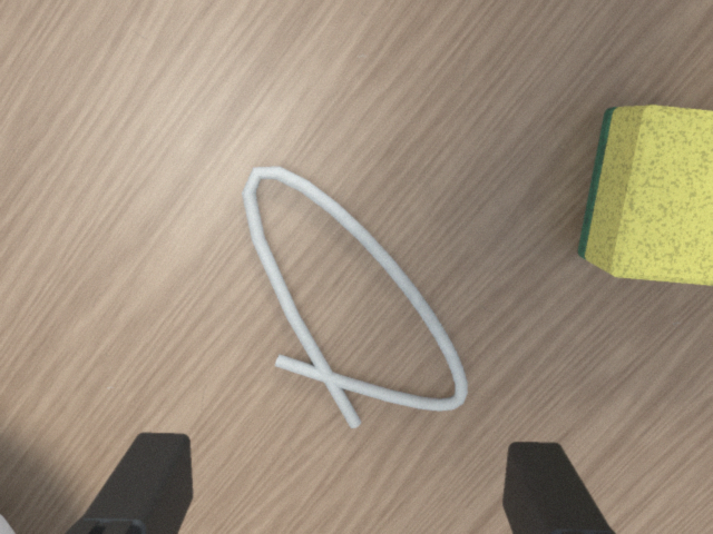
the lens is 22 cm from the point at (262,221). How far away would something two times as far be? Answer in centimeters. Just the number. 44
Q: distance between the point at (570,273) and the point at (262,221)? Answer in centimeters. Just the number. 12.2
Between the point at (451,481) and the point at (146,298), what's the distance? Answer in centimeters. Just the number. 14.8
